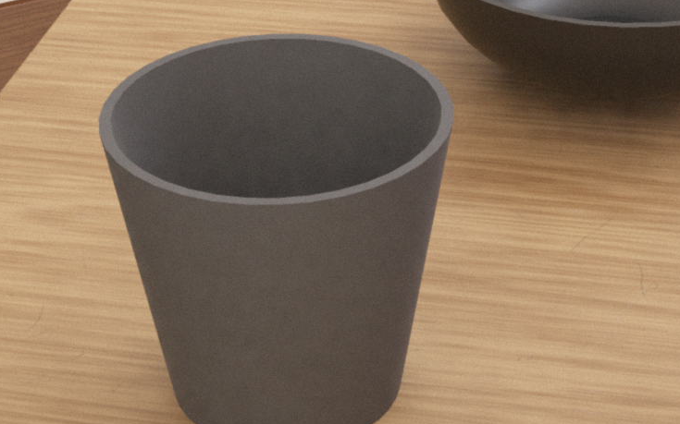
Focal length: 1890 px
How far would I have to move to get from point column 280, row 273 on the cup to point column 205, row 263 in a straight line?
They're about 0.7 inches apart.
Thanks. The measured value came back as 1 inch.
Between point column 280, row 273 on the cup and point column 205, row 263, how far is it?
The stated value is 1 inch.
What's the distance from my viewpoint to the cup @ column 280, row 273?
That's 24.5 inches.
